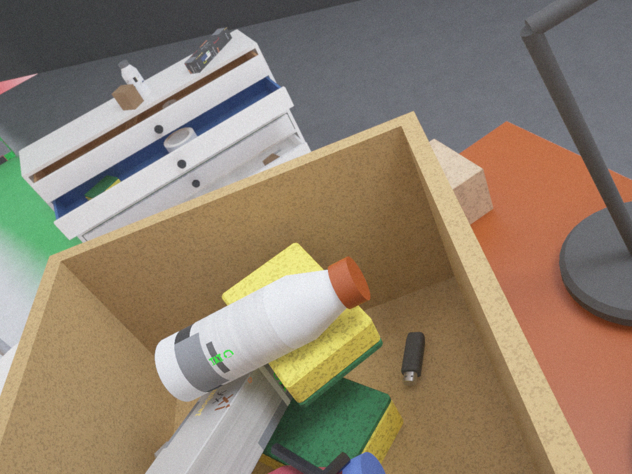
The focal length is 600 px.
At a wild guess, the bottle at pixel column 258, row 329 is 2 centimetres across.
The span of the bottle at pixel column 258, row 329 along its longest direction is 14 centimetres.
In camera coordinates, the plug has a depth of 48 centimetres.
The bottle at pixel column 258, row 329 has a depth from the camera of 36 centimetres.
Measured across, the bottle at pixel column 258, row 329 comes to 4 centimetres.
